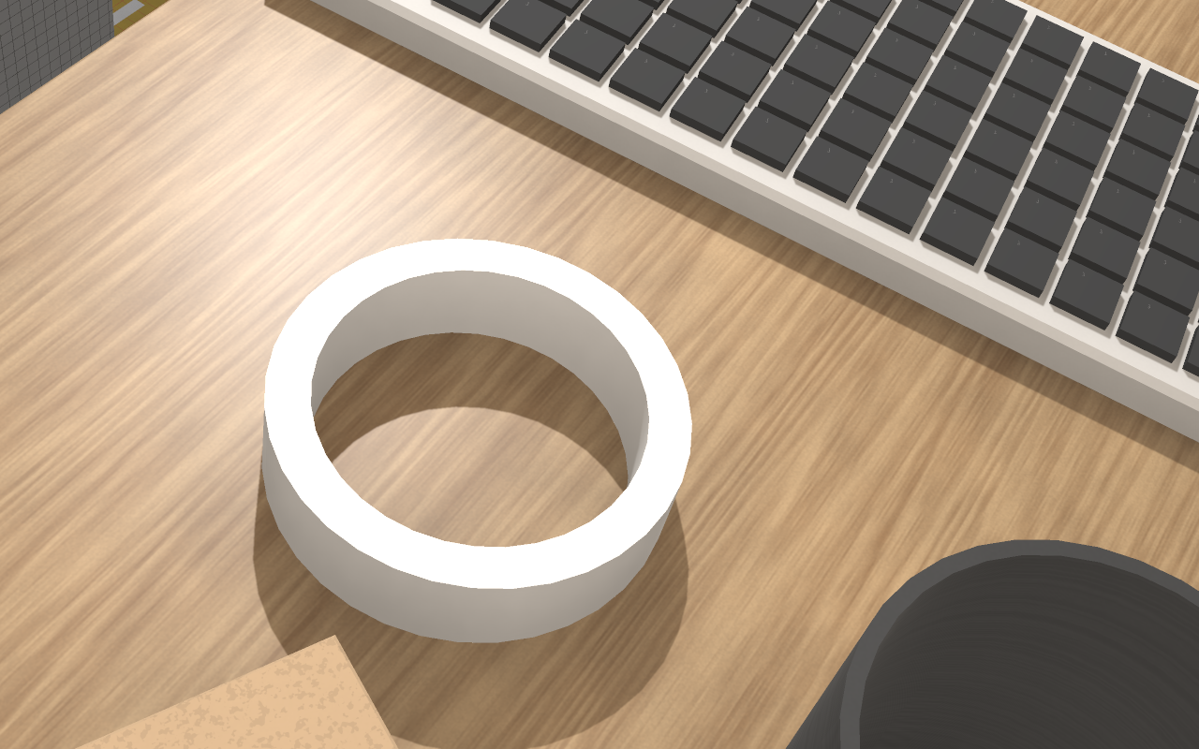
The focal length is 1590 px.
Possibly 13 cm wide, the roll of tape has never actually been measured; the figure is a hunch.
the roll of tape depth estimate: 39 cm.
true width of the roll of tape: 9.4 cm.
